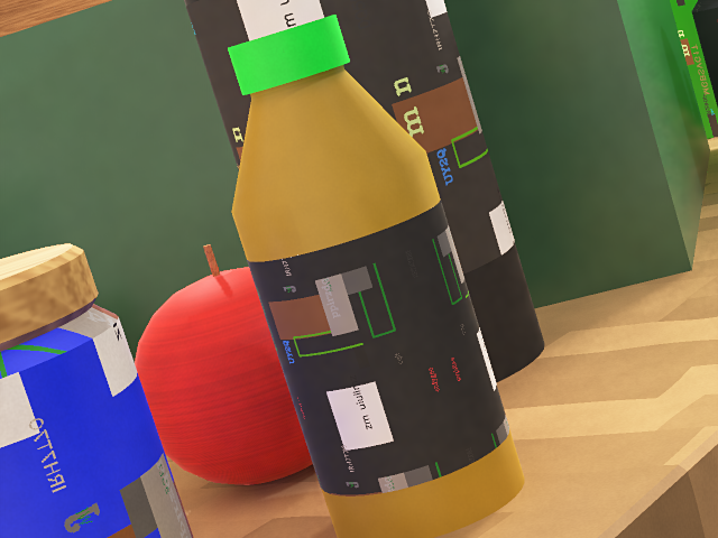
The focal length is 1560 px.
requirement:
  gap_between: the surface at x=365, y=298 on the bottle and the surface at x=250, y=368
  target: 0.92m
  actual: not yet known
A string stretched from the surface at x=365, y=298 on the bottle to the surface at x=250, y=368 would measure 0.085m.
